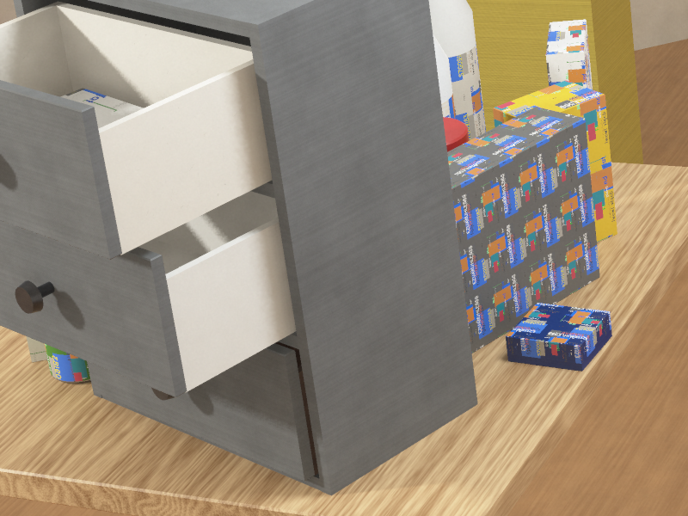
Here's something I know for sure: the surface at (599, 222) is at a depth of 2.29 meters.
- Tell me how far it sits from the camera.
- 2.29 meters
